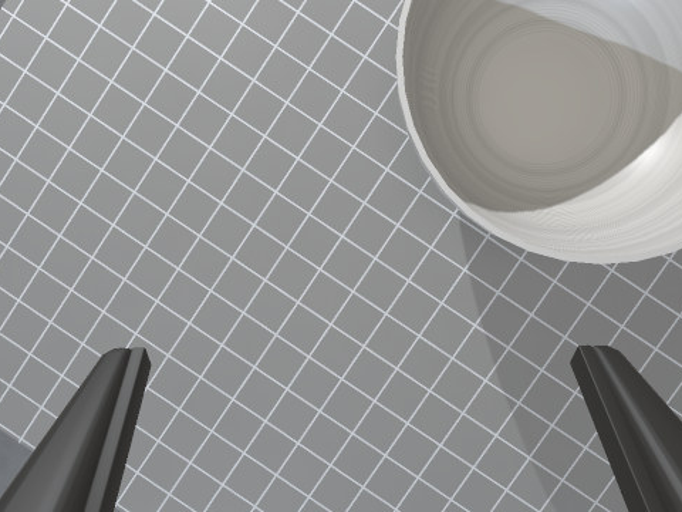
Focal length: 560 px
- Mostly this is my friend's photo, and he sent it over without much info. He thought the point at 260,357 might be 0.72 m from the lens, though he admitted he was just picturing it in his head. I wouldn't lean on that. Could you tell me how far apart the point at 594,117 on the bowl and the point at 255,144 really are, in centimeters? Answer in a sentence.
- Between the point at 594,117 on the bowl and the point at 255,144, the distance is 20.6 centimetres.
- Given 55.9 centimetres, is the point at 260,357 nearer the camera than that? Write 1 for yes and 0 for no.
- 1
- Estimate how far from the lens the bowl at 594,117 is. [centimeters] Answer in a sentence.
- Seen from the camera, the bowl at 594,117 lies at a depth of 34.1 centimetres.
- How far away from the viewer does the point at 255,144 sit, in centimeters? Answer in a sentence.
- The depth of the point at 255,144 is 34.7 centimetres.
